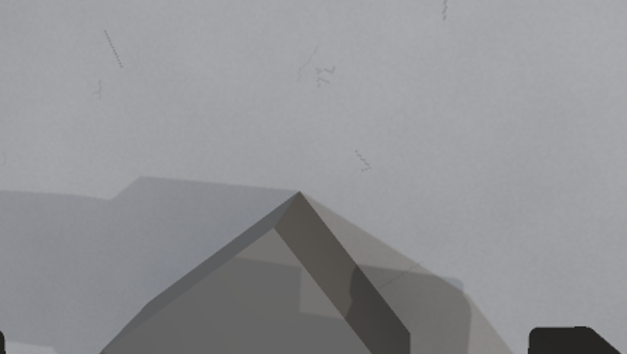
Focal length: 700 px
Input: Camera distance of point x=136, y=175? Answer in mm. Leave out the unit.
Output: 137
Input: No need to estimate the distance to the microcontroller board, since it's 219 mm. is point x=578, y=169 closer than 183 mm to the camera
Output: yes
